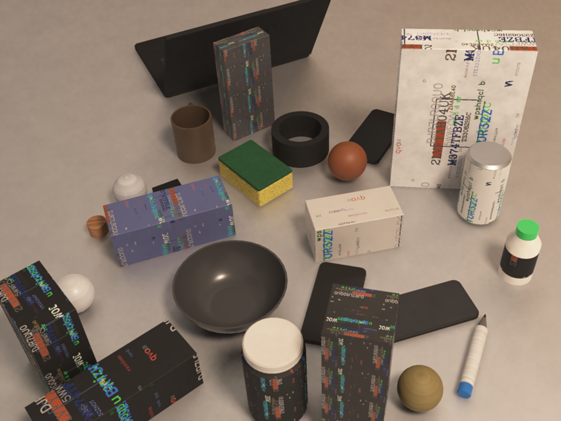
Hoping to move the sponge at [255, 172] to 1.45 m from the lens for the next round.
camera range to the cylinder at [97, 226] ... 1.11 m
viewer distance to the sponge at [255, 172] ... 1.16 m
